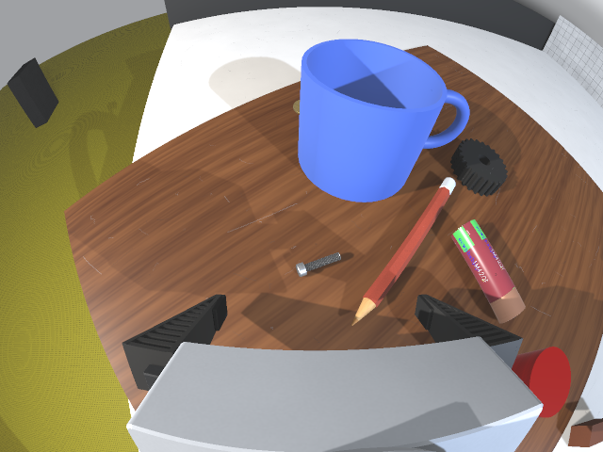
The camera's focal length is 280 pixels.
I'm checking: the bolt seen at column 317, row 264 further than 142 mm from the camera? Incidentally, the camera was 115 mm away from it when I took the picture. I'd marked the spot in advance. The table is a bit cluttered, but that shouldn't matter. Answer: no
